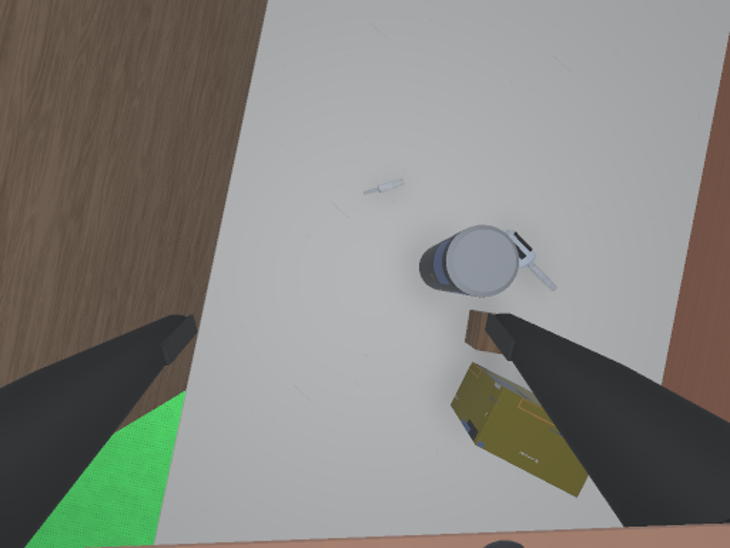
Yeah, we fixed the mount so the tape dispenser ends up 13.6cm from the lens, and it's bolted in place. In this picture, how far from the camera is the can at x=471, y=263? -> Estimated at 21.4cm.
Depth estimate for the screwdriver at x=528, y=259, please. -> Somewhere near 32.1cm.
